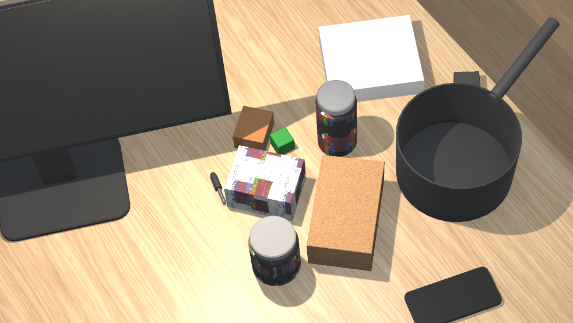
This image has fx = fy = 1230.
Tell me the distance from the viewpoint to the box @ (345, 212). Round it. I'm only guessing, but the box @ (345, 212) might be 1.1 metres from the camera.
2 metres.
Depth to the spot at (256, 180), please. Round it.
2 metres.
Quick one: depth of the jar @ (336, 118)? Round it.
2 metres.
